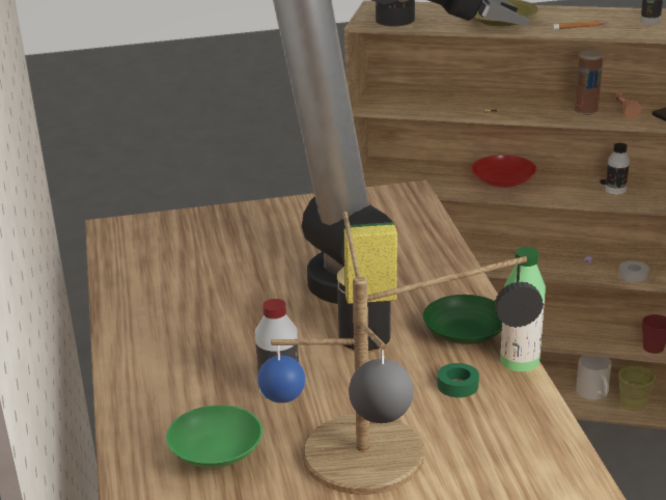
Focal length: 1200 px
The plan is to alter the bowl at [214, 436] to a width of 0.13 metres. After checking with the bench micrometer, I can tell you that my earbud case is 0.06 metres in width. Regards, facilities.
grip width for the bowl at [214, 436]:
0.12 metres
